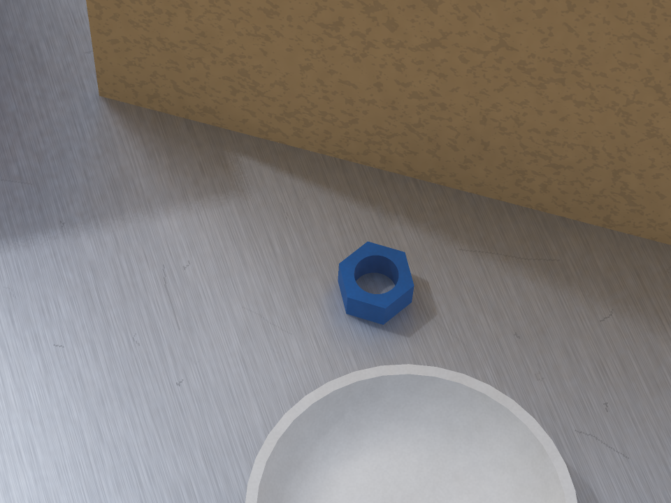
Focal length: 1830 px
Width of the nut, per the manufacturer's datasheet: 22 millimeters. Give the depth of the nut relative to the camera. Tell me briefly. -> The nut has a depth from the camera of 530 millimeters.
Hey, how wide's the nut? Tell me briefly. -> The nut measures 22 millimeters across.
